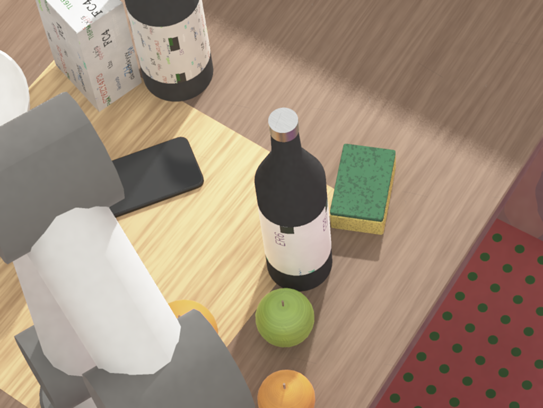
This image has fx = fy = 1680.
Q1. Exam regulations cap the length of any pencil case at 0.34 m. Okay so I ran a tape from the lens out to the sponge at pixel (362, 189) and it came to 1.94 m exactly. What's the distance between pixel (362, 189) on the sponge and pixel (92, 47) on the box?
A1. 0.36 m

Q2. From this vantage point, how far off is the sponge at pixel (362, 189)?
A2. 1.94 m

